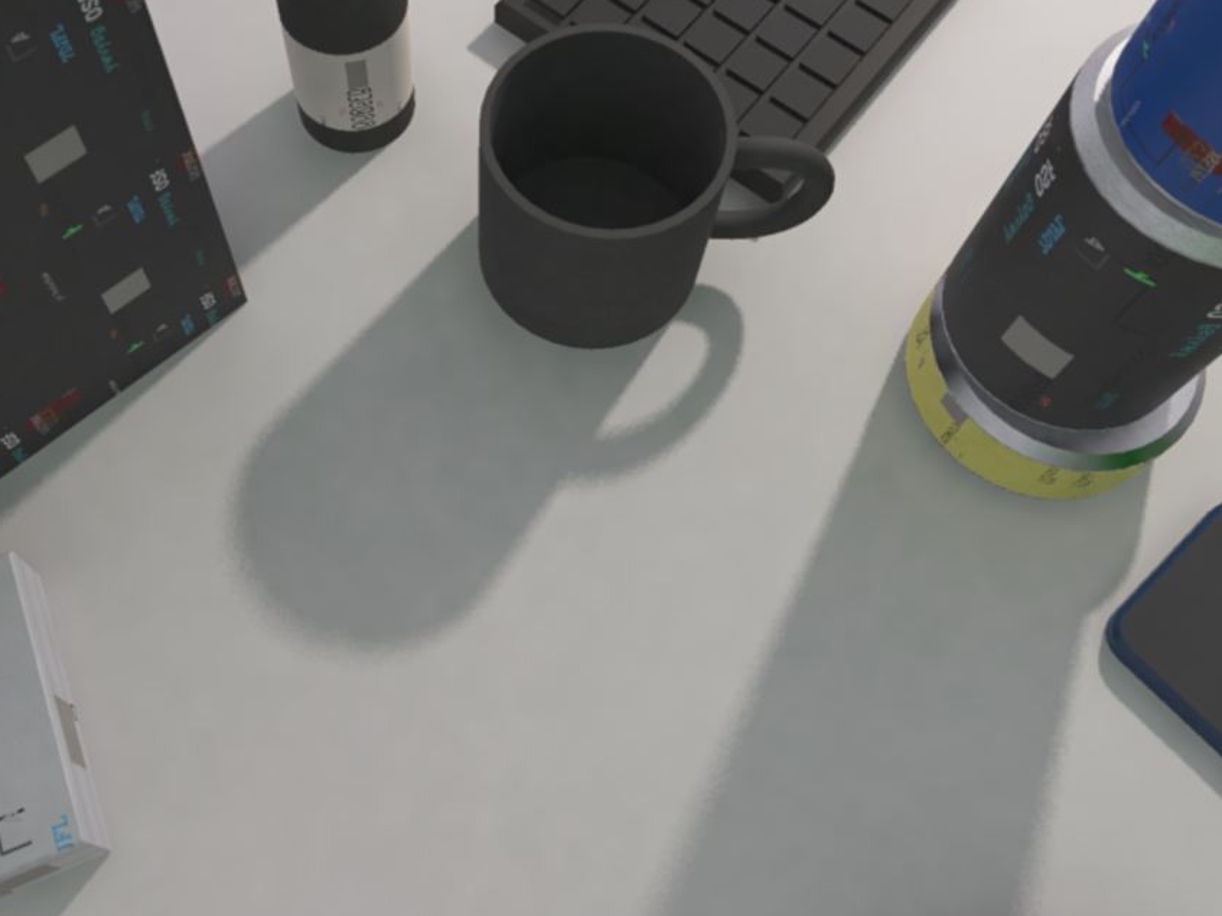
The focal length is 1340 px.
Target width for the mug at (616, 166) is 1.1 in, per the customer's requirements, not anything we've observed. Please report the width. ~3.9 in
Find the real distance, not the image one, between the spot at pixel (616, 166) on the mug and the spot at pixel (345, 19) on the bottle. ~4.6 in
